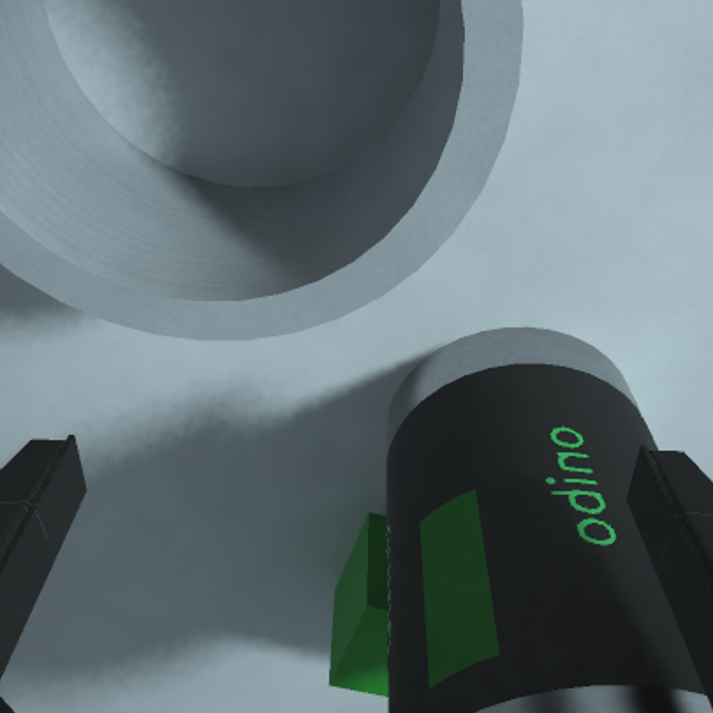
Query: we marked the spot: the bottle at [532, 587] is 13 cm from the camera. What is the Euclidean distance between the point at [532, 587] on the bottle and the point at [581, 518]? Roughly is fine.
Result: 2 cm.
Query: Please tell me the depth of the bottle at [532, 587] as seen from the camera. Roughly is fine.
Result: 13 cm.
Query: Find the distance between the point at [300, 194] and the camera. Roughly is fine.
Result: 17 cm.
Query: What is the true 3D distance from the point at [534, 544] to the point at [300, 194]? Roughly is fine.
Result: 9 cm.
